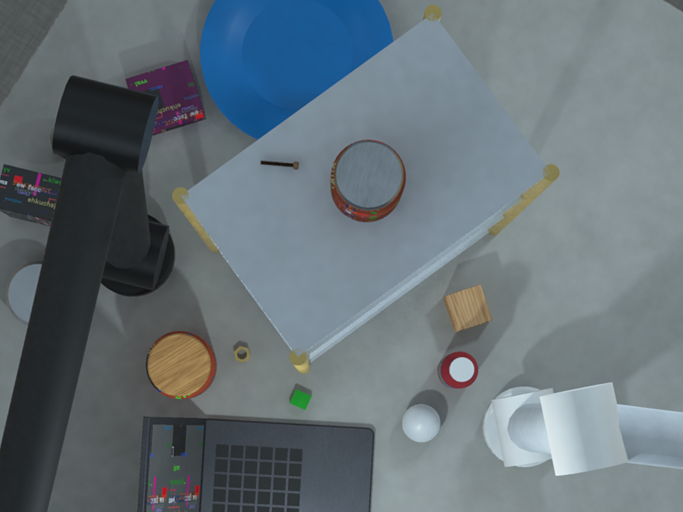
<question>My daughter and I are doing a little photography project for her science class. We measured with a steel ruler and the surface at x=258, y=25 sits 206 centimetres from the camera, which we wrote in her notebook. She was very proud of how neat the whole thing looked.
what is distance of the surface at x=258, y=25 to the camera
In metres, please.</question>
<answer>According to the information above, 2.06 metres.</answer>
